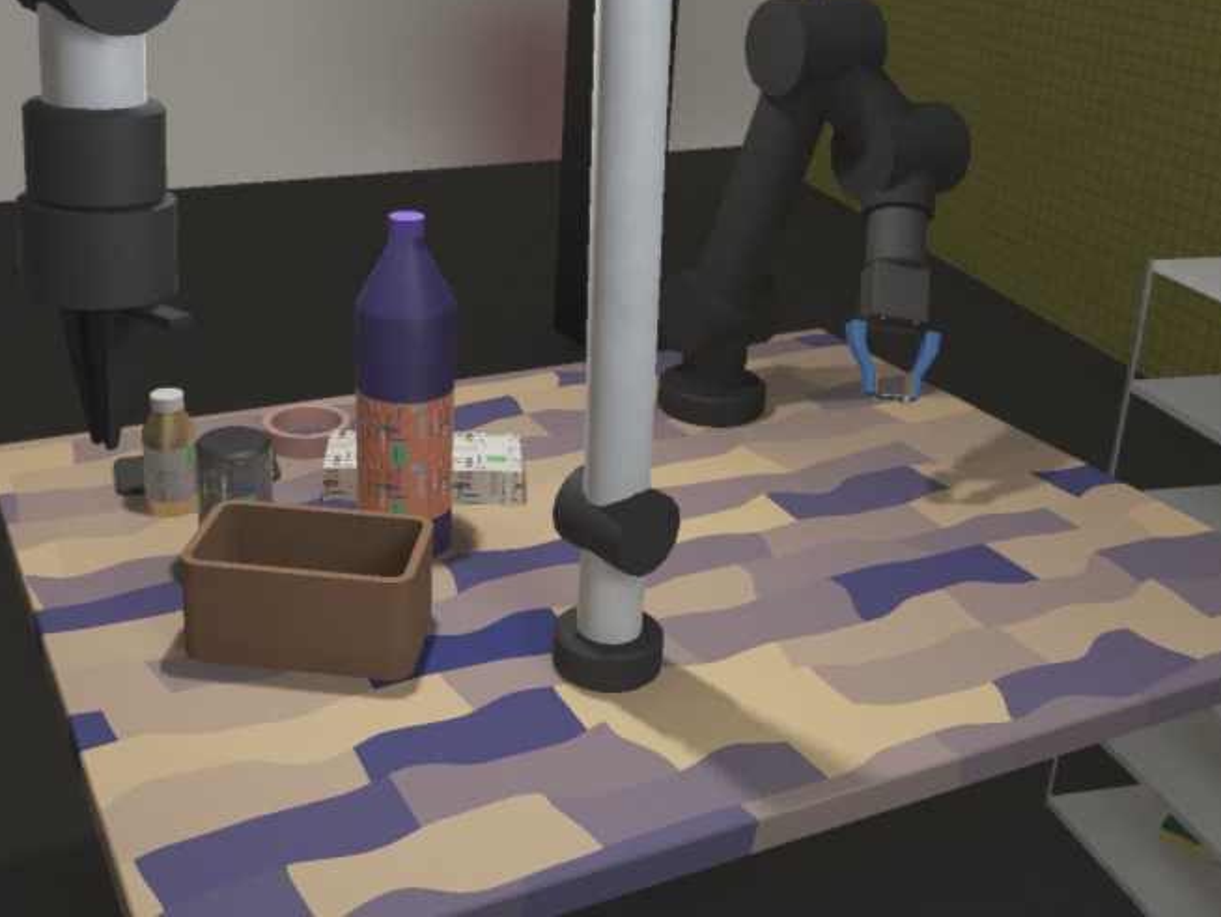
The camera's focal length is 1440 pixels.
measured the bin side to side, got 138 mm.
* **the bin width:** 138 mm
